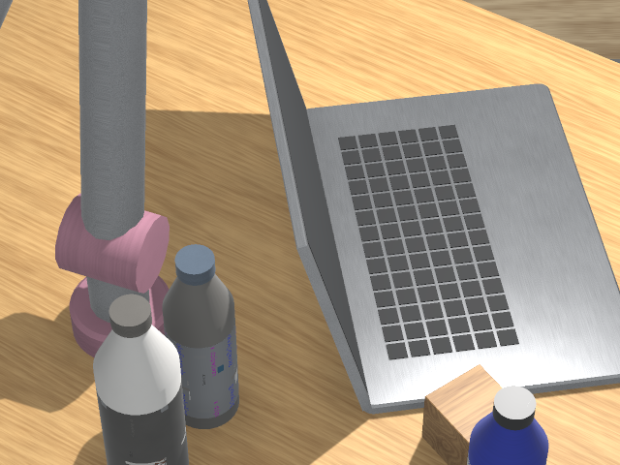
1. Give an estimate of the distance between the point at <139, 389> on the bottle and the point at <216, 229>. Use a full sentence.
Going straight from the point at <139, 389> on the bottle to the point at <216, 229> covers 0.33 m.
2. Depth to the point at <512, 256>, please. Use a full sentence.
The distance between the lens and the point at <512, 256> is 1.58 m.
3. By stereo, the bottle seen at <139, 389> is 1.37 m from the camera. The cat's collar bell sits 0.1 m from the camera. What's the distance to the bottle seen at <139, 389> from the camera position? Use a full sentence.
The distance from the camera to the bottle seen at <139, 389> is 1.37 m.
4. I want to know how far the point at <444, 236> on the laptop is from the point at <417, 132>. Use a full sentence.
The Euclidean distance from the point at <444, 236> on the laptop to the point at <417, 132> measures 0.14 m.
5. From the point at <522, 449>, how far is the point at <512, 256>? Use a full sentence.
A string stretched from the point at <522, 449> to the point at <512, 256> would measure 0.33 m.
